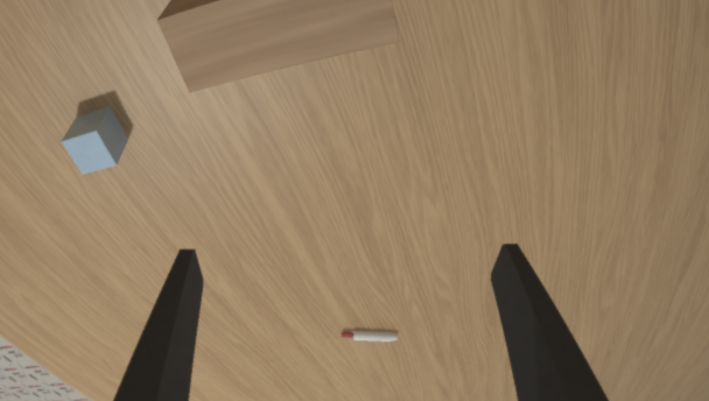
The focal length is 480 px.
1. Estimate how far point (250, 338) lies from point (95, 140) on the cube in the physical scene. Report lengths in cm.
Around 25.5 cm, point to point.
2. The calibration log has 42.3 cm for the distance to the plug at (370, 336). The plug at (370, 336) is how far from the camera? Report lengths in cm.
It's 42.3 cm away.
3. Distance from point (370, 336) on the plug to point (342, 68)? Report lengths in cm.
I get 26.1 cm.
